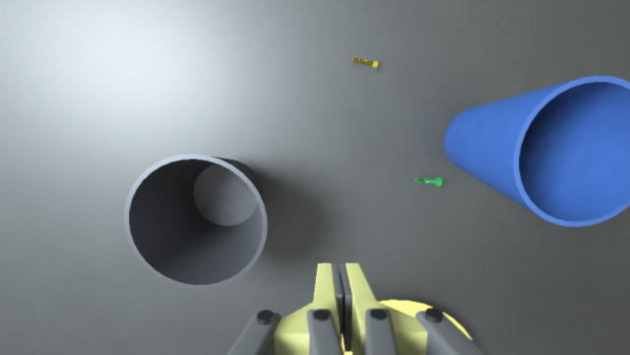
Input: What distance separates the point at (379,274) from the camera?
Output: 305 mm.
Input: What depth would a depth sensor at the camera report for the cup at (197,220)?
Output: 274 mm.
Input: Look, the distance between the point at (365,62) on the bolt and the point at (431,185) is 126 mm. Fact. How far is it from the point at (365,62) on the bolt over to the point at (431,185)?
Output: 126 mm.
